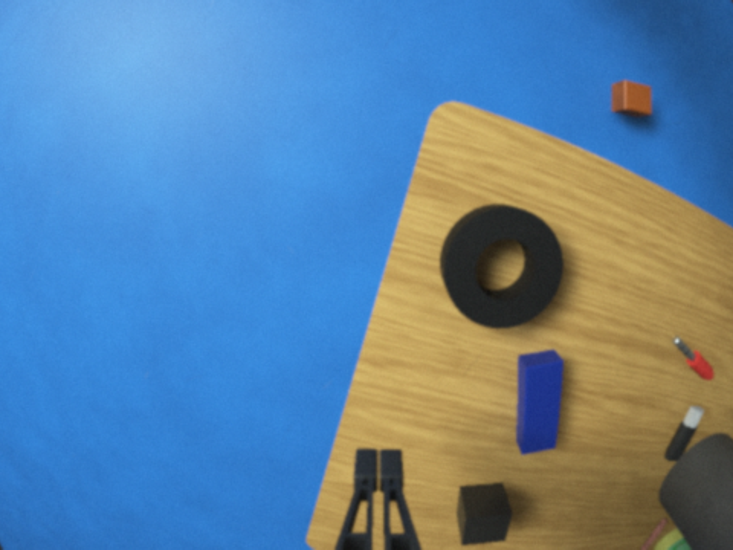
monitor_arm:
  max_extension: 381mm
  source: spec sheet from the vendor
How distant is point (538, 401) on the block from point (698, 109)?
214mm

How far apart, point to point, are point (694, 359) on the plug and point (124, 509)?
504mm

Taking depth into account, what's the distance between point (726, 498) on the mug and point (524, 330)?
224mm

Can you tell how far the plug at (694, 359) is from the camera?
208mm

